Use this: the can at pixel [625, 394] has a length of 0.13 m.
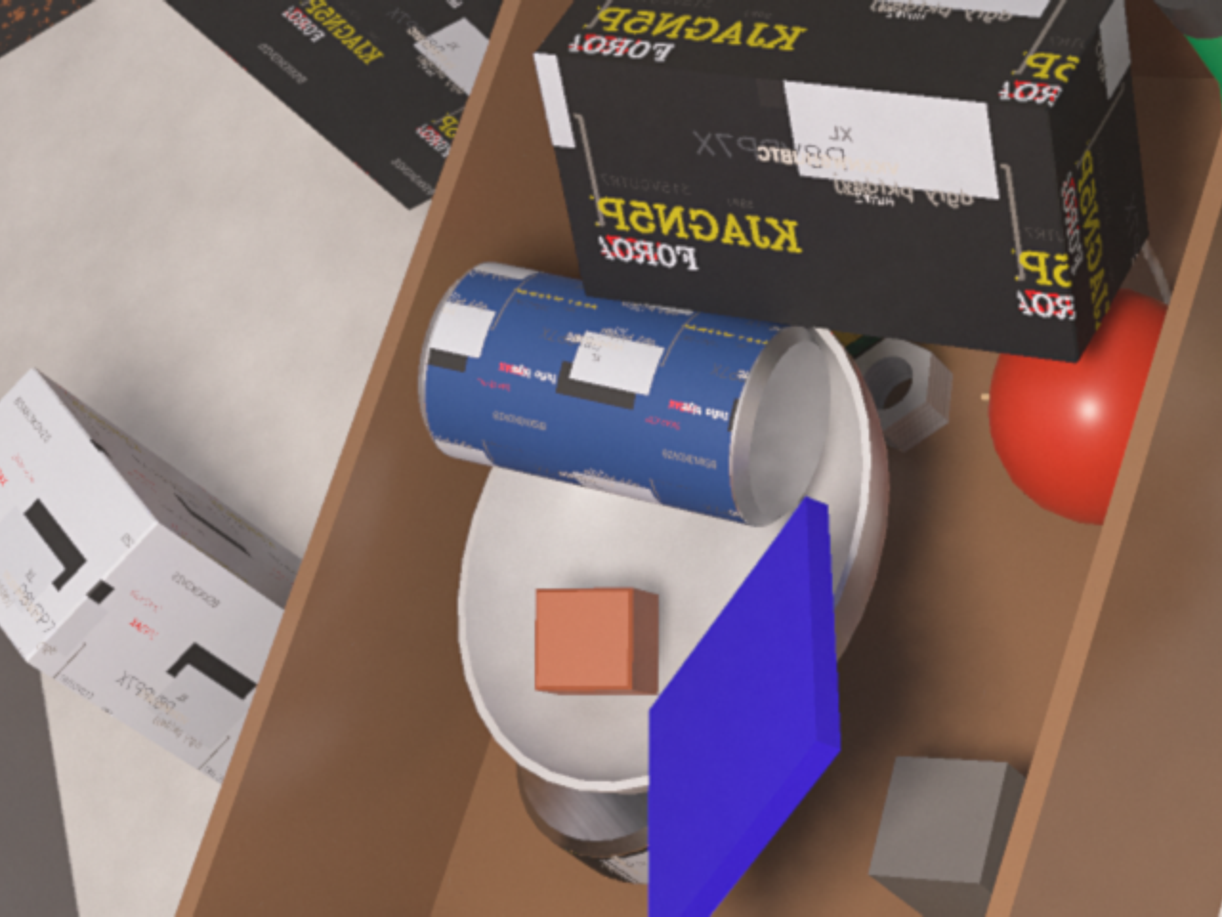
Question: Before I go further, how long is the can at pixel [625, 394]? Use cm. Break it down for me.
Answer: Physical size ~ 13.0 cm, as given
No estimate is needed, so the answer is 13.0 cm.
